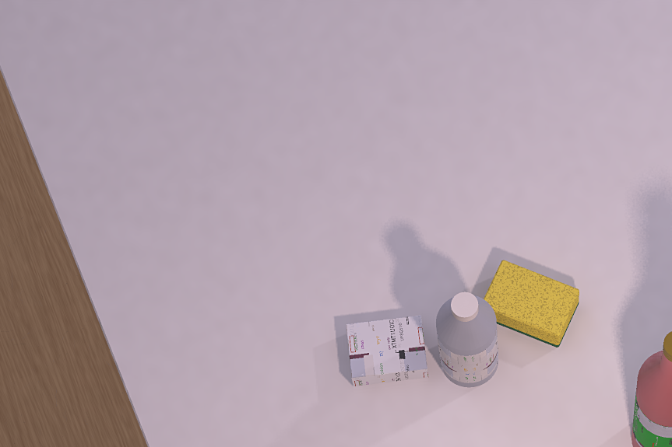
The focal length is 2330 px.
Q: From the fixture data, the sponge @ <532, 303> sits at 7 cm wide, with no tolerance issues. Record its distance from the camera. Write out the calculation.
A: Physical size: about 7.0 cm (given)
Endpoints: (518, 332), (541, 274)
Size in pixels = sqrt((541 - 518)^2 + (332 - 274)^2) = 62 px
Depth = focal length * physical size / size in pixels = 2330 * 7.0 / 62 = 263.1 cm
